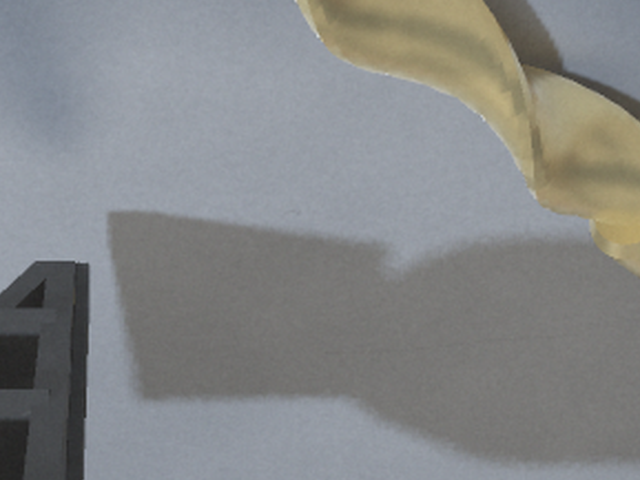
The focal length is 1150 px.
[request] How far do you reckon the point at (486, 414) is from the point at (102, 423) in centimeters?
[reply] 5.2
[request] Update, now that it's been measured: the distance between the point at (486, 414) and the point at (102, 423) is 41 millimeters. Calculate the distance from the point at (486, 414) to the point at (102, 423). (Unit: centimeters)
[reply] 4.1
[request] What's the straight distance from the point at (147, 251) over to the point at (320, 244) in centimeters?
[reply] 1.5
